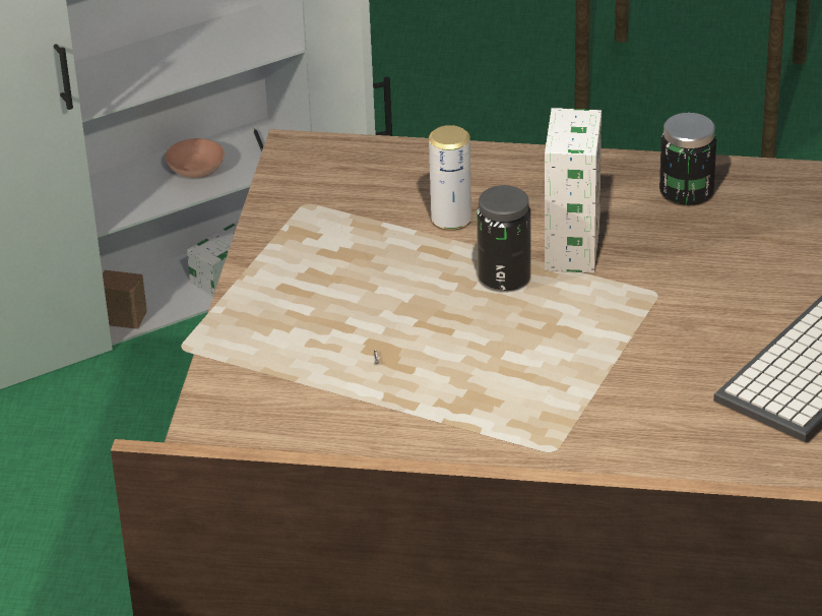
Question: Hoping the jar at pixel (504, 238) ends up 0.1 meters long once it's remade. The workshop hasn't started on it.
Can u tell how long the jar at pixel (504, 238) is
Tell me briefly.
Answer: I make the jar at pixel (504, 238) about 0.13 meters.

